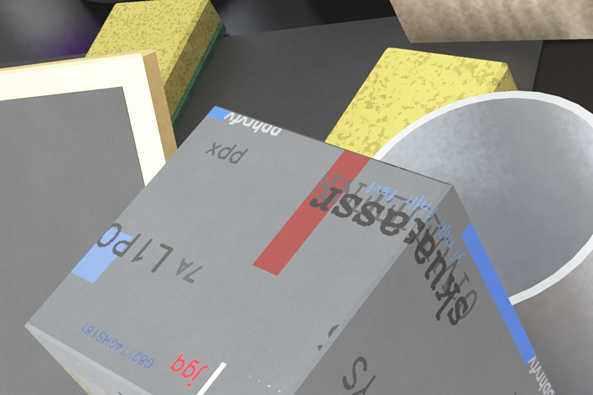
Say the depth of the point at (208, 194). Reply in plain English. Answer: The z-distance from the camera to the point at (208, 194) is 297 millimetres.
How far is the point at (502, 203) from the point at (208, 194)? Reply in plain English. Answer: Measured in 3D, the distance from the point at (502, 203) to the point at (208, 194) is 185 millimetres.
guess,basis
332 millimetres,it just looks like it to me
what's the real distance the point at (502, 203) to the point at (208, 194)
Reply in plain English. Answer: The 3D distance between the point at (502, 203) and the point at (208, 194) comes to 185 millimetres.
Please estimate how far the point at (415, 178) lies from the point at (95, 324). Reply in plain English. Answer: Measured point to point, the point at (415, 178) and the point at (95, 324) are 75 millimetres apart.
